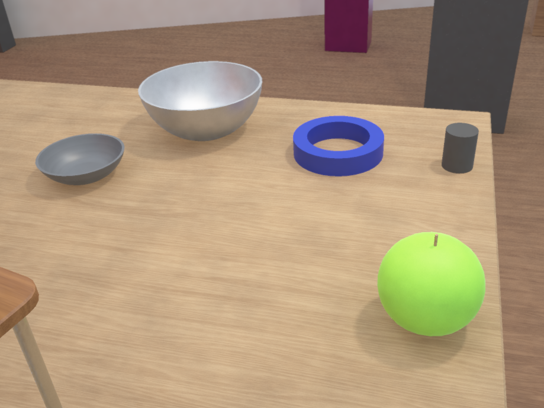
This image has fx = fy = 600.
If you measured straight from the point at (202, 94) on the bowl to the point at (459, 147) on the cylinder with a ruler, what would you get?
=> ~37 centimetres
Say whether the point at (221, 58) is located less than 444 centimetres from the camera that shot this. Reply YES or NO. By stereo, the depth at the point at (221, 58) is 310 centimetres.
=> YES
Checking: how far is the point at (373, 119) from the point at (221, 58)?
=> ~240.1 centimetres
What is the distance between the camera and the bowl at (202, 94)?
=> ~85.8 centimetres
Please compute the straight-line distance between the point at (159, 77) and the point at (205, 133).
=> ~13.4 centimetres
